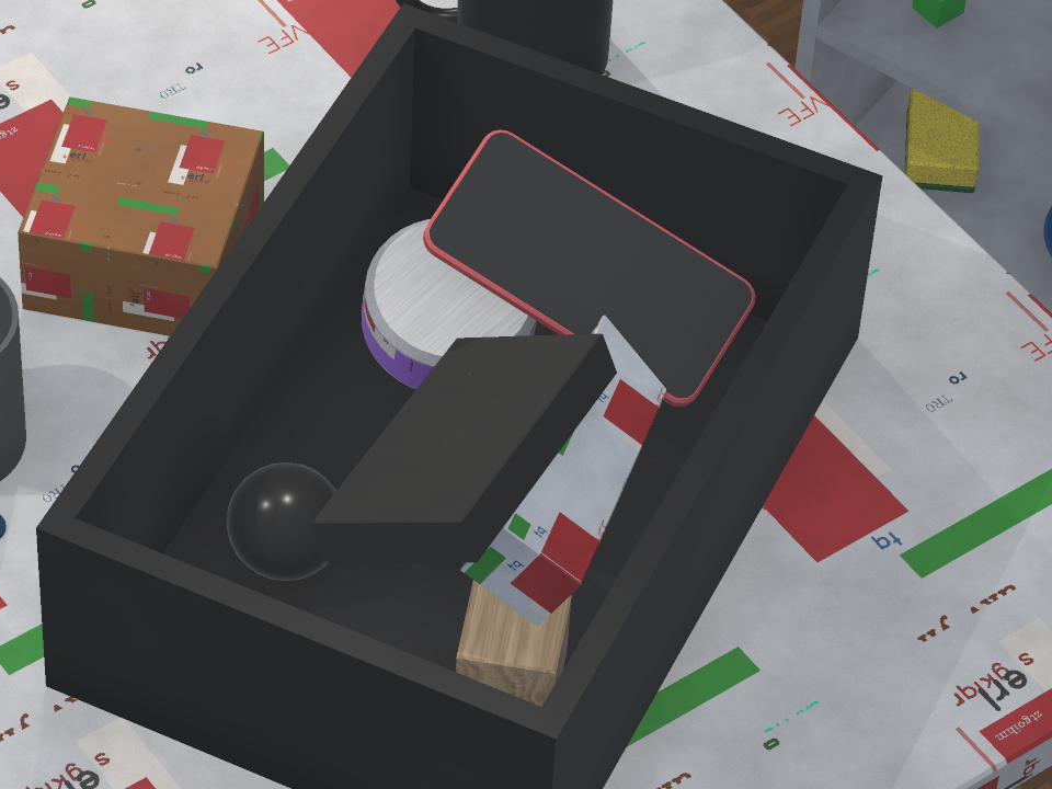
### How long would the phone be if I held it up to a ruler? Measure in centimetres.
15

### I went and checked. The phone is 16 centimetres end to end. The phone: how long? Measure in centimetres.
16

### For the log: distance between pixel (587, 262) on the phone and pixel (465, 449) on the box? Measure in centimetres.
16

